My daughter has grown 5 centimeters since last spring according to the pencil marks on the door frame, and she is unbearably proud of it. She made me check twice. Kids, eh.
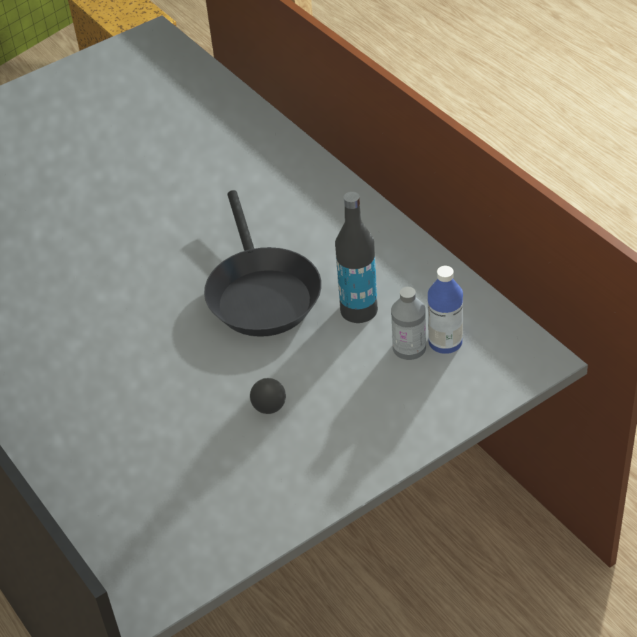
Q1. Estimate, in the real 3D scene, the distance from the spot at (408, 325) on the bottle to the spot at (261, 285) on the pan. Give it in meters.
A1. 0.38 m

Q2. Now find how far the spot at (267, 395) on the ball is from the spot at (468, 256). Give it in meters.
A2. 0.77 m

